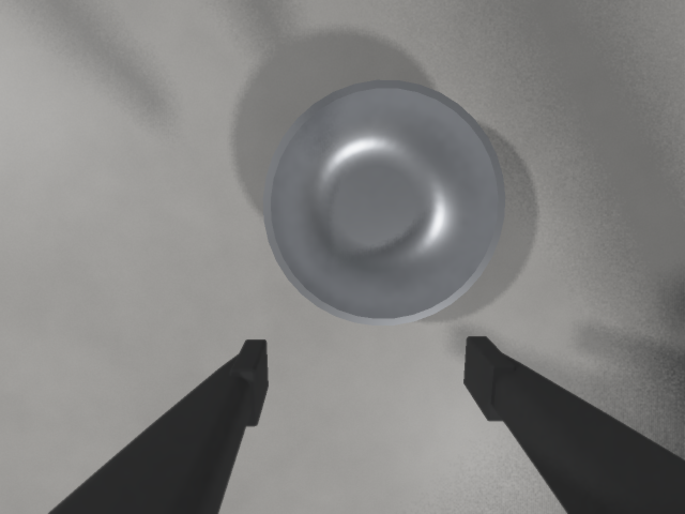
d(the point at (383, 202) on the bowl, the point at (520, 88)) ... 8.3 centimetres
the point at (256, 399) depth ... 9.1 centimetres
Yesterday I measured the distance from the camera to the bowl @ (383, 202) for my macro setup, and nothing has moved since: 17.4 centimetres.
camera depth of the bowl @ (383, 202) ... 17.4 centimetres
